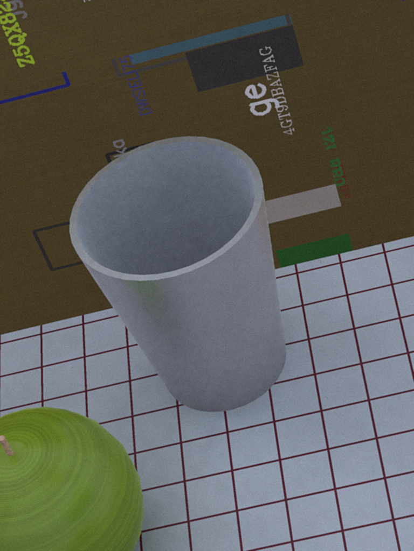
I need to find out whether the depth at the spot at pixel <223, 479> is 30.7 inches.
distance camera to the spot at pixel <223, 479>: 26 inches
